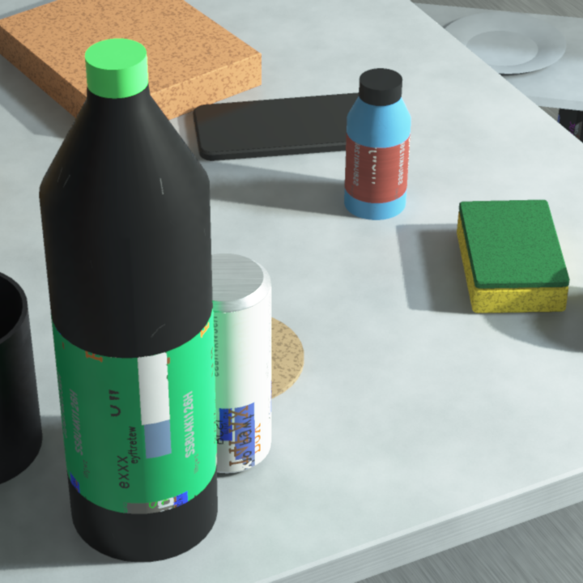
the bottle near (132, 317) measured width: 86 millimeters
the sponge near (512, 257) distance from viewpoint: 1118 millimeters
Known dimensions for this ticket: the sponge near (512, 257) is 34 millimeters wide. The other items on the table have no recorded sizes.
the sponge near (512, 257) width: 34 millimeters
